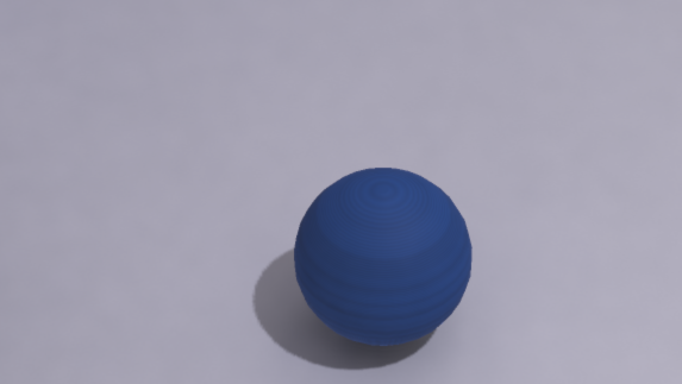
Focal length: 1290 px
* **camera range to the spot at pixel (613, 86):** 16 inches
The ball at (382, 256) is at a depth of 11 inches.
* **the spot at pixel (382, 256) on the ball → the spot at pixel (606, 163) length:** 4 inches
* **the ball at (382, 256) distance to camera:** 11 inches
